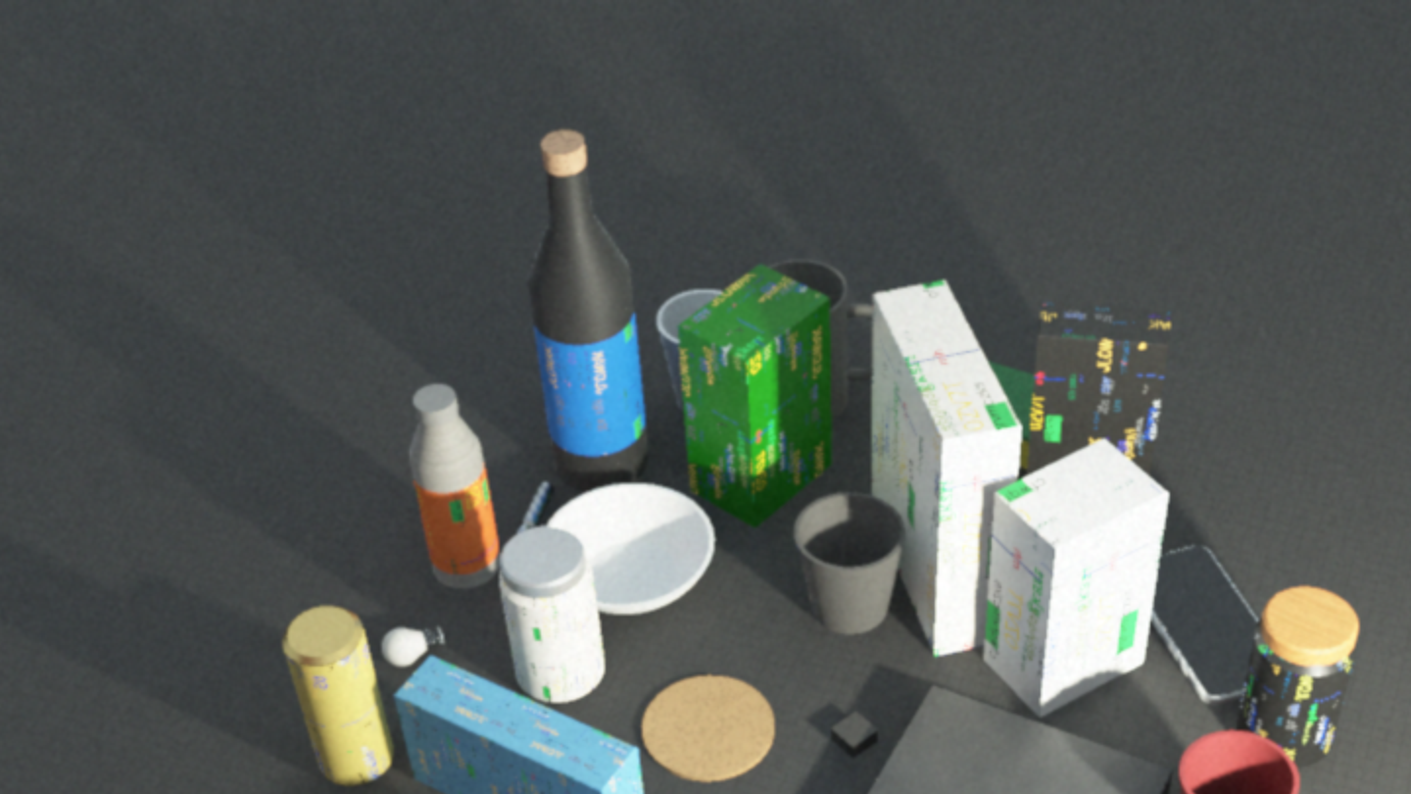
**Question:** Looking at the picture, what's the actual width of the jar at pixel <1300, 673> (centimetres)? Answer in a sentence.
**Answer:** Width-wise, the jar at pixel <1300, 673> comes in at 6 cm.

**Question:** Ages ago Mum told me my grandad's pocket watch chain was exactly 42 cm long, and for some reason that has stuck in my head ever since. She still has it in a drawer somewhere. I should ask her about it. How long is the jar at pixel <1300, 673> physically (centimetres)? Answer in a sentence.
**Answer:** The overall length of the jar at pixel <1300, 673> works out to 11 cm.

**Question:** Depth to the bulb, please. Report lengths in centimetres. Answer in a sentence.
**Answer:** In camera coordinates, the bulb has a depth of 150 cm.

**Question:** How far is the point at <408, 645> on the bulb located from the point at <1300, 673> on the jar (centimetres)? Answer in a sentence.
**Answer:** Between the point at <408, 645> on the bulb and the point at <1300, 673> on the jar, the distance is 62 cm.

